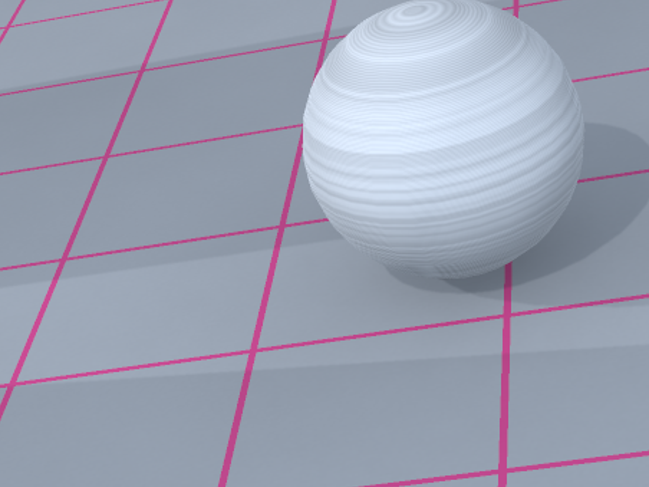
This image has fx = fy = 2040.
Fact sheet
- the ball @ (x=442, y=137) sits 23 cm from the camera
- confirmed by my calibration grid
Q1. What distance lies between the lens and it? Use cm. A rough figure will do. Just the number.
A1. 23

